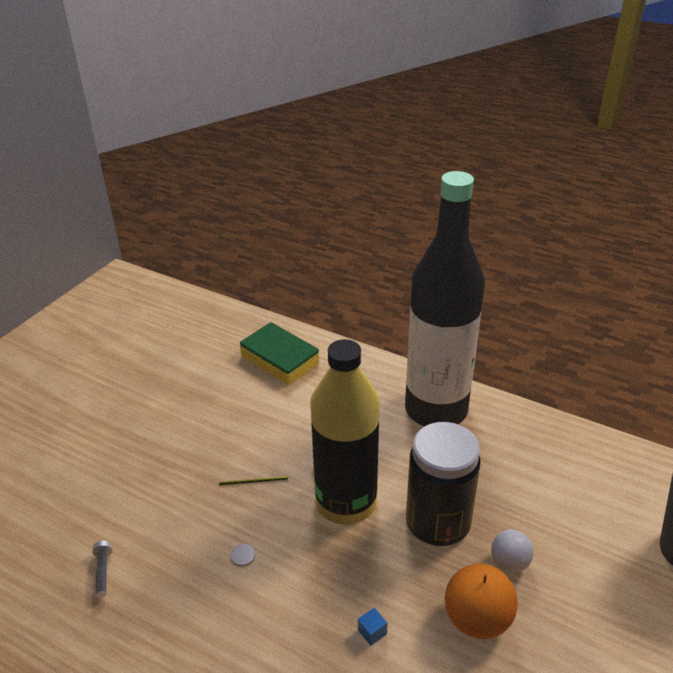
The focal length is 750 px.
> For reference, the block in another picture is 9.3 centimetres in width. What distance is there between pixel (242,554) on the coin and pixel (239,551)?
Approximately 0.5 centimetres
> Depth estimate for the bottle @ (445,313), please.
Approximately 77.2 centimetres
